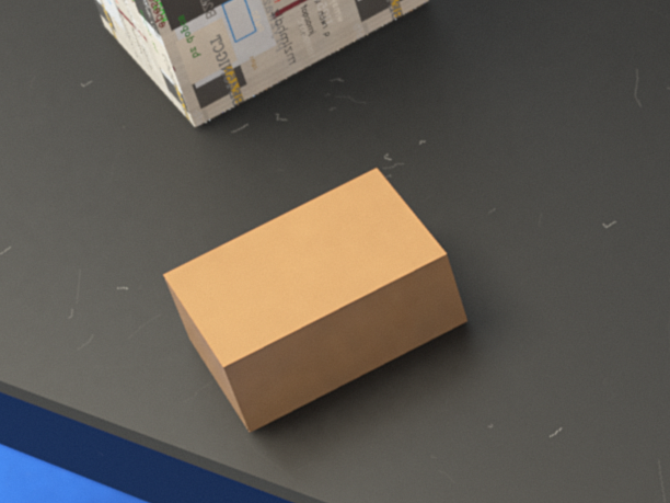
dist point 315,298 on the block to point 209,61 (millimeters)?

118 mm.

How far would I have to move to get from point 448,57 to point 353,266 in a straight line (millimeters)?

113 mm.

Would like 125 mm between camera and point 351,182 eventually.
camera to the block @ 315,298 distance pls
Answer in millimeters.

634 mm.

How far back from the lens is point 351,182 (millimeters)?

663 mm.

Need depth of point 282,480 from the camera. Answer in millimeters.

624 mm.

